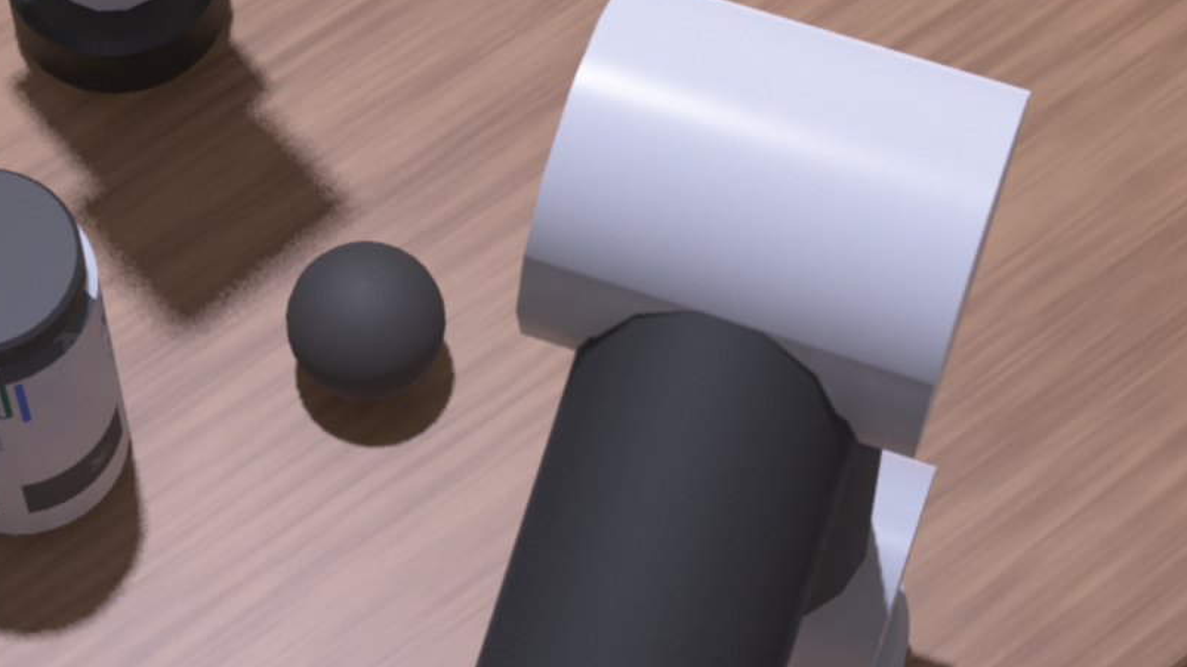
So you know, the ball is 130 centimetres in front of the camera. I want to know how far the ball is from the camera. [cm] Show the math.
Distance ≈ 130.0 cm (given)
There's nothing to calculate: the depth is 130.0 cm.
